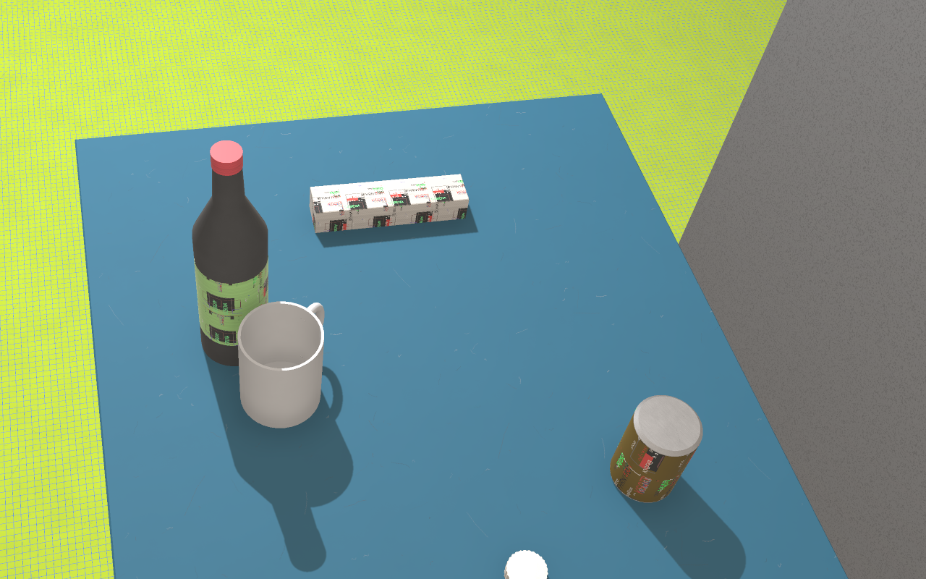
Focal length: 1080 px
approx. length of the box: 201 mm
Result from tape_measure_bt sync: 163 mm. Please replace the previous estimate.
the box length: 163 mm
